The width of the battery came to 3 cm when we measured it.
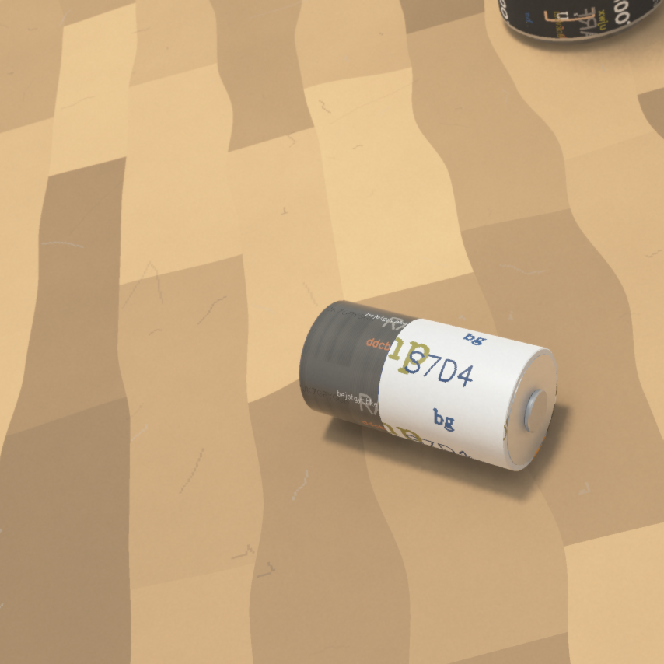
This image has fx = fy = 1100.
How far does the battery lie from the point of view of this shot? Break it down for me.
Physical size ≈ 3.0 cm (your figure)
Endpoints: (412, 440), (442, 323)
Size in pixels = √((442 - 412)² + (440 - 323)²) = 121 px
Depth = focal length · physical size / size in pixels = 1100 · 3.0 / 121 = 27.3 cm
